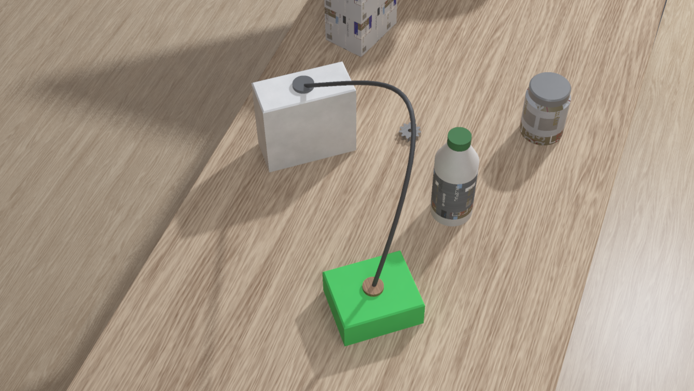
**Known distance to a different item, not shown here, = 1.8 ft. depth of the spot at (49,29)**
8.3 ft.

